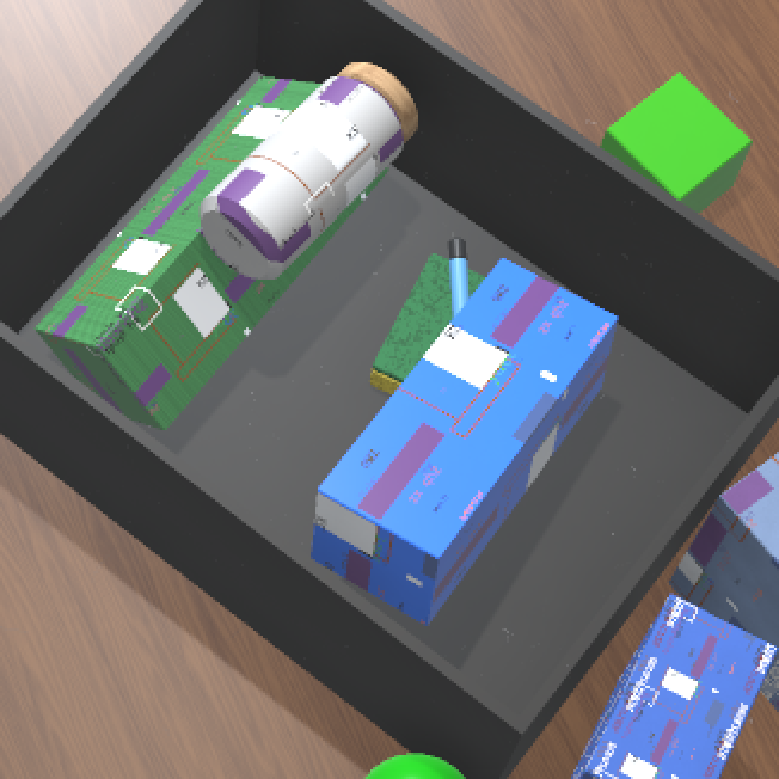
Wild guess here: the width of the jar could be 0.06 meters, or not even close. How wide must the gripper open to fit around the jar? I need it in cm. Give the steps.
Depth ≈ 146.5 cm
Opposite edges: (273, 133), (346, 206)
Size in the image = √((346 - 273)² + (206 - 133)²) = 103 px
Focal length ≈ 2560 px
True size = depth × size in the image / focal length = 146.5 × 103 / 2560 = 5.9 cm
